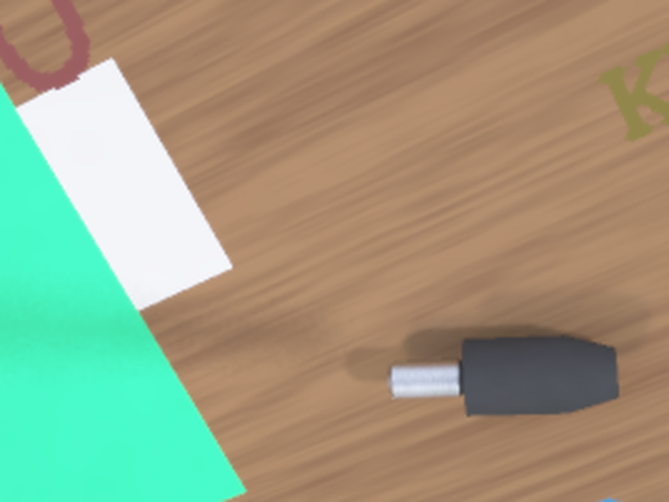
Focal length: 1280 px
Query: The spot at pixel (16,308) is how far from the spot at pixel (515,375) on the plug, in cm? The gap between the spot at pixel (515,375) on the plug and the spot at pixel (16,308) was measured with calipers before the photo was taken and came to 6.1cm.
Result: 6.1cm
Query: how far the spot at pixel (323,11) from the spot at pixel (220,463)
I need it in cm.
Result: Approx. 5.9cm
